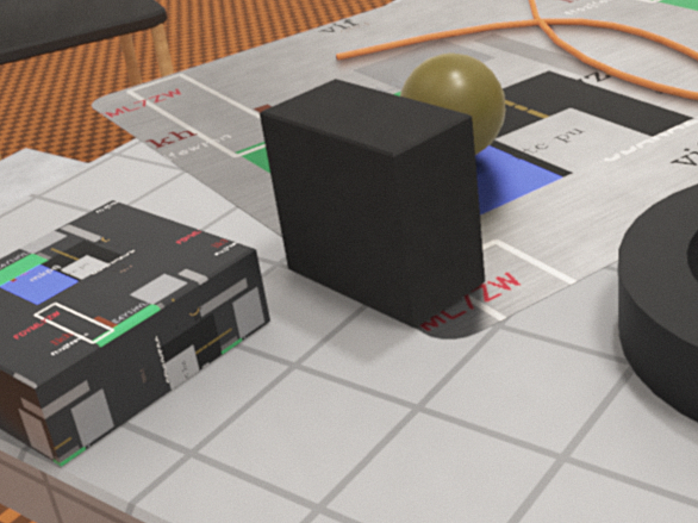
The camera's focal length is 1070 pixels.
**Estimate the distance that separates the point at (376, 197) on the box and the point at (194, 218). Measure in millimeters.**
Somewhere around 124 mm.

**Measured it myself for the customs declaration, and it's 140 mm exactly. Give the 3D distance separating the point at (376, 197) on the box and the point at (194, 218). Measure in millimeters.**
140 mm

